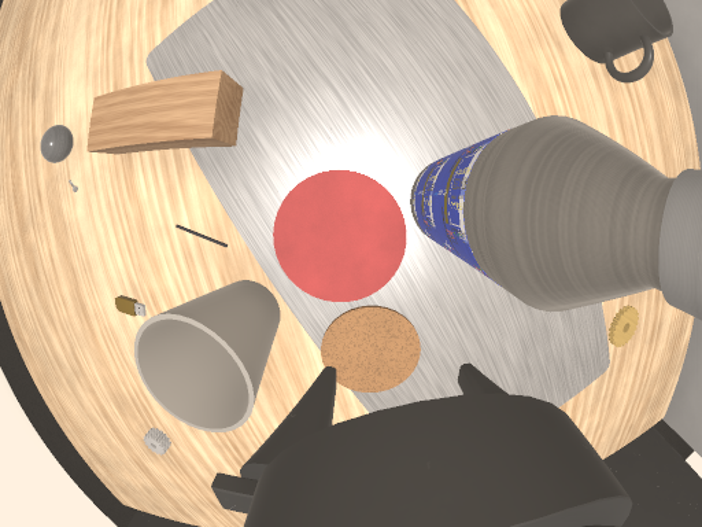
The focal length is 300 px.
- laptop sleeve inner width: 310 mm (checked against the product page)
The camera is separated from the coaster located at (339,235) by 223 mm.
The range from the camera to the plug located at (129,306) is 242 mm.
